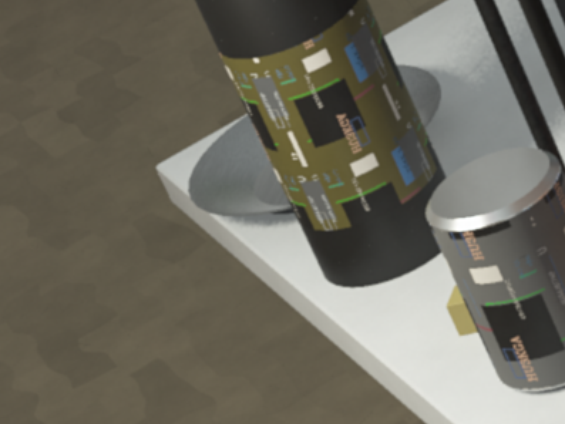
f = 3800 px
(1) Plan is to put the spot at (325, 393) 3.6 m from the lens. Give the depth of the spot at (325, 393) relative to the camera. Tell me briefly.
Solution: 3.86 m, roughly.
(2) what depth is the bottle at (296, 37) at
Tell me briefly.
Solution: 2.08 m from the camera.
